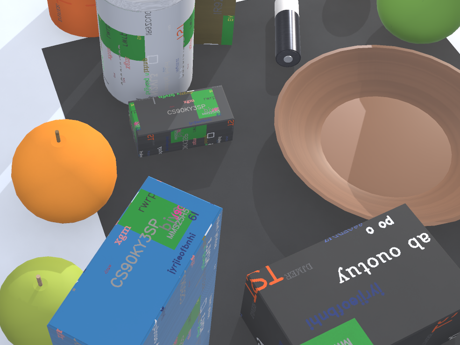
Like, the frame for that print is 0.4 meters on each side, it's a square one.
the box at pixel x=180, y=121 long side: 0.08 meters.
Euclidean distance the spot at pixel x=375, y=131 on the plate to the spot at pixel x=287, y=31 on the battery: 0.12 meters.
